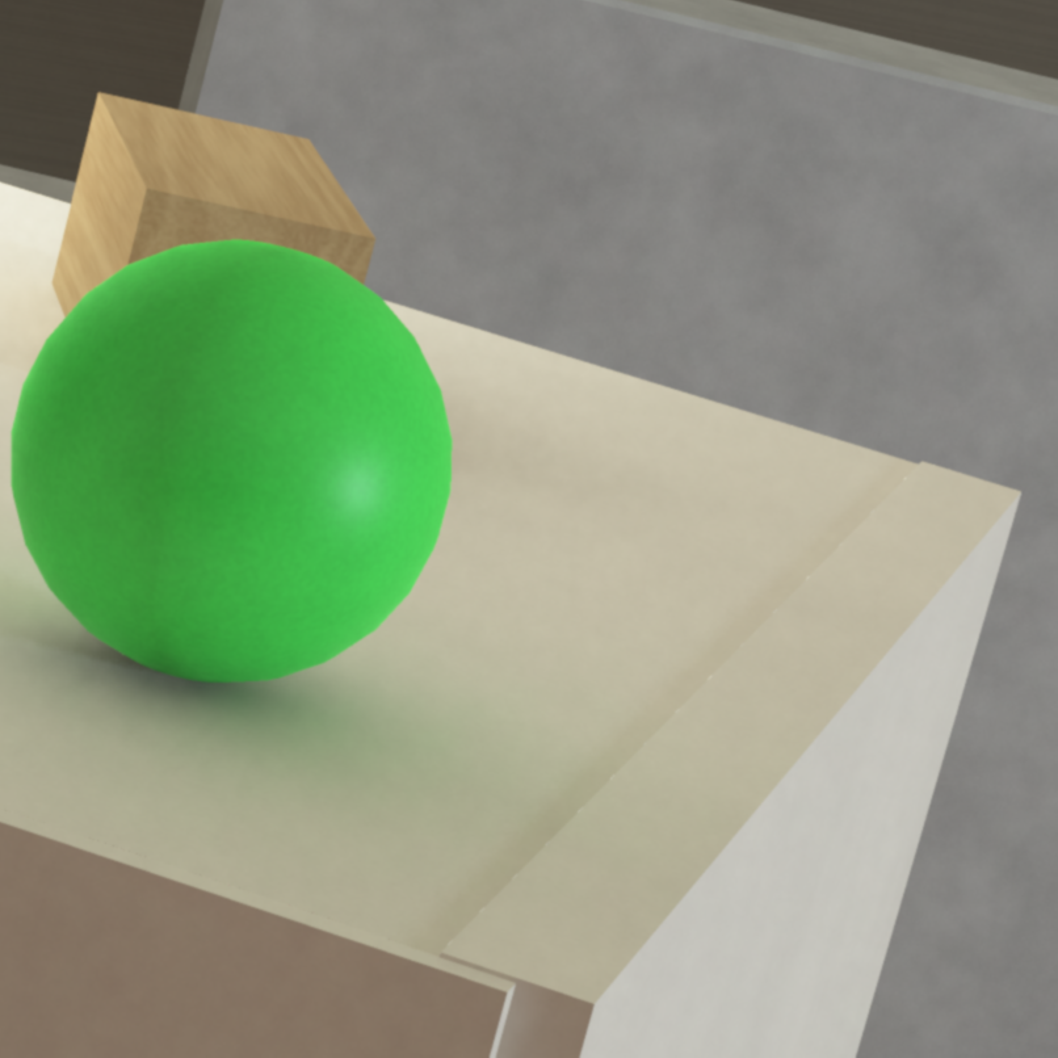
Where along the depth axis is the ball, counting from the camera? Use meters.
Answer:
Around 0.534 meters.
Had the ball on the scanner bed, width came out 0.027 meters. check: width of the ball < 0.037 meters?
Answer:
Yes.
